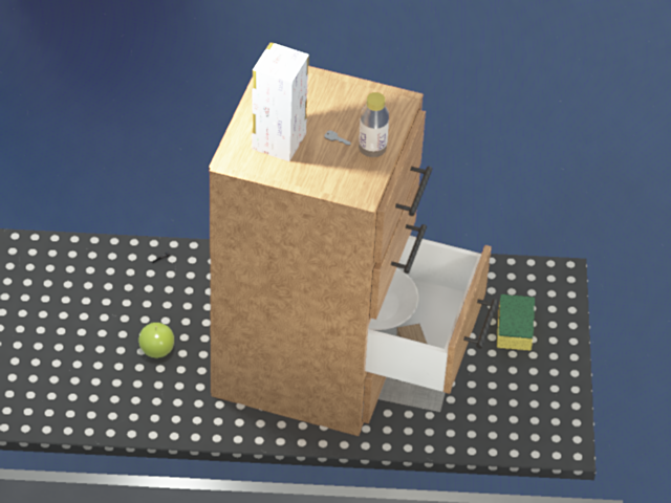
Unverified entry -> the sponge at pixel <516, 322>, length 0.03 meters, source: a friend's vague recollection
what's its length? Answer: 0.1 meters.
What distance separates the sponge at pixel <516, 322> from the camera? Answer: 4.41 meters.
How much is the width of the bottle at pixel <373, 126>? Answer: 0.05 meters.
